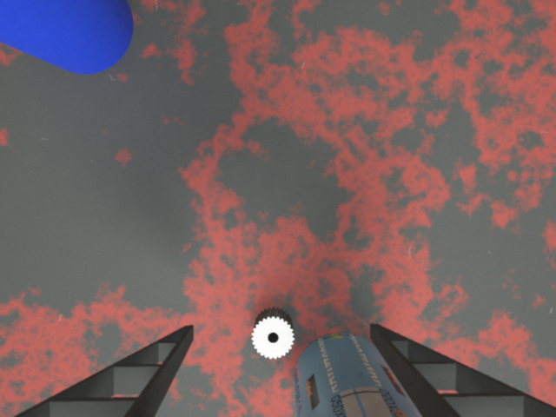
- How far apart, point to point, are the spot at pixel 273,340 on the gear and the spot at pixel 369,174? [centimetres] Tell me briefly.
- Just about 10.4 centimetres.
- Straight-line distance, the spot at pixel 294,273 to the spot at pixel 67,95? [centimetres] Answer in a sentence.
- I get 16 centimetres.
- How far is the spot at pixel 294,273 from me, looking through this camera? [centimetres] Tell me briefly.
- Close to 18.9 centimetres.
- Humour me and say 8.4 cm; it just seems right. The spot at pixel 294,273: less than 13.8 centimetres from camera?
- no
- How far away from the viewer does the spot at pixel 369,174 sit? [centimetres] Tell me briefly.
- Looks like 18.8 centimetres.
